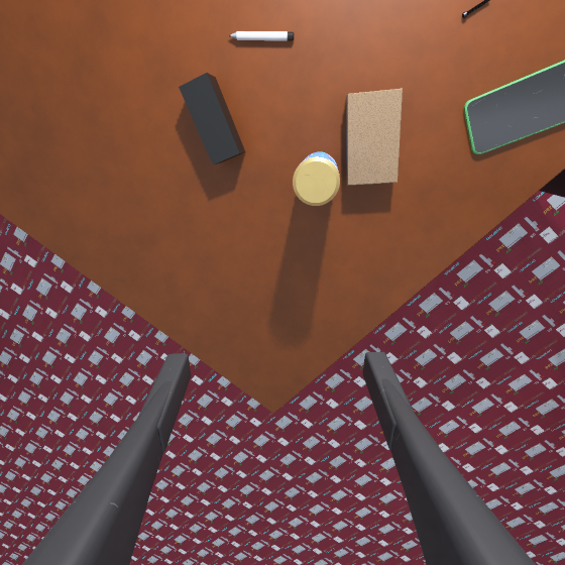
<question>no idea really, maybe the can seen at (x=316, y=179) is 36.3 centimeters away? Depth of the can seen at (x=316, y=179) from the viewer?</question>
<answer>about 37.4 centimeters</answer>
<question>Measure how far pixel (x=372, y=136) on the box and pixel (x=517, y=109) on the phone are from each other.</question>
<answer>about 18.3 centimeters</answer>
